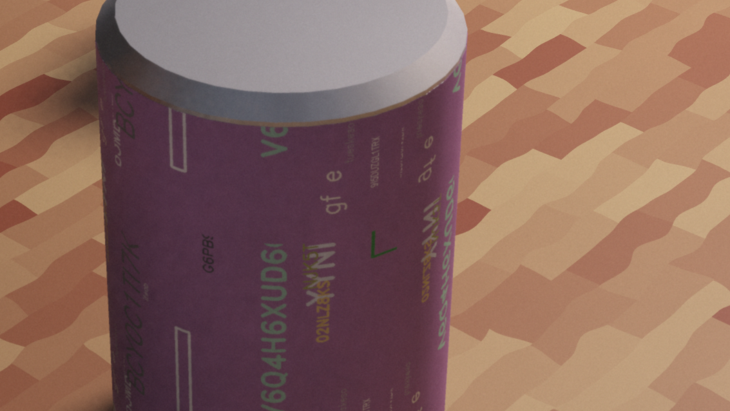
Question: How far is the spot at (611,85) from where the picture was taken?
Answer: about 62.8 cm

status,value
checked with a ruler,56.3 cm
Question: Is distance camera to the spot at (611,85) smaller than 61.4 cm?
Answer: yes

